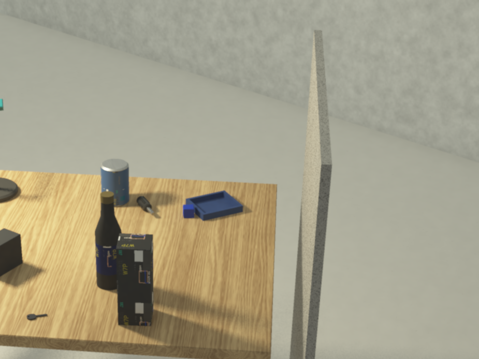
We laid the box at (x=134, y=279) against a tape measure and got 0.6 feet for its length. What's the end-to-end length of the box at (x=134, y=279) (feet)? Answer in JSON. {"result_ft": 0.6}
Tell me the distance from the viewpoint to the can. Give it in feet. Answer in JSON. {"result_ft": 7.8}
